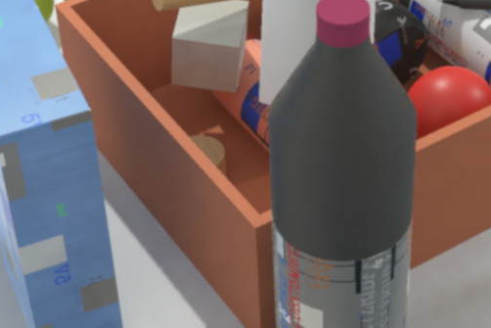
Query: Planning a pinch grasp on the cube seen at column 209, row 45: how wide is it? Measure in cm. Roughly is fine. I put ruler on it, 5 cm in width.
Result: 5 cm
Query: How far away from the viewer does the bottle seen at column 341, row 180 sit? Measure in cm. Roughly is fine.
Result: The depth is 67 cm.
